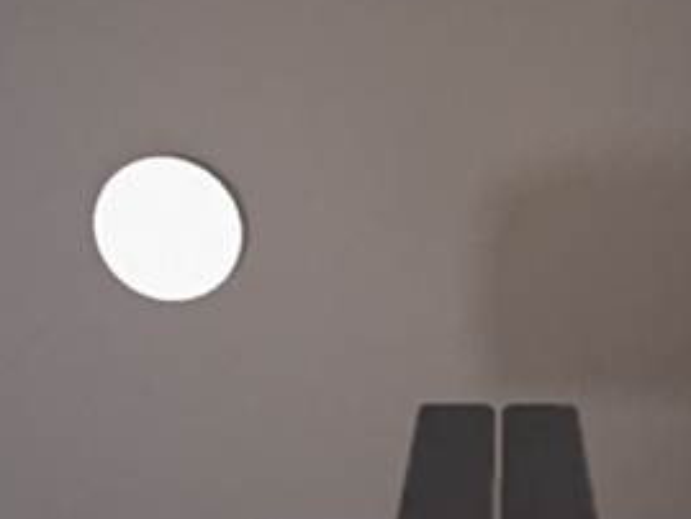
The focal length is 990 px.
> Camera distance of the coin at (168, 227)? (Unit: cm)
15.6
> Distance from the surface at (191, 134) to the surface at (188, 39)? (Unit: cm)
1.4
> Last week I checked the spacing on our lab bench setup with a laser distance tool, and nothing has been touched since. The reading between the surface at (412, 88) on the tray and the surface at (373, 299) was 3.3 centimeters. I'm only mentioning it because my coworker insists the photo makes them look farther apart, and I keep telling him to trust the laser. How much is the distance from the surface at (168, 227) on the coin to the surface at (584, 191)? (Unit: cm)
6.3
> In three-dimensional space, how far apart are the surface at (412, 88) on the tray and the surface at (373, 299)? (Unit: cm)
3.3
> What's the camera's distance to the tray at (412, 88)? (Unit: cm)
14.7
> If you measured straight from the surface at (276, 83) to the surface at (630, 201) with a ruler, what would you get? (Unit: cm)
5.6
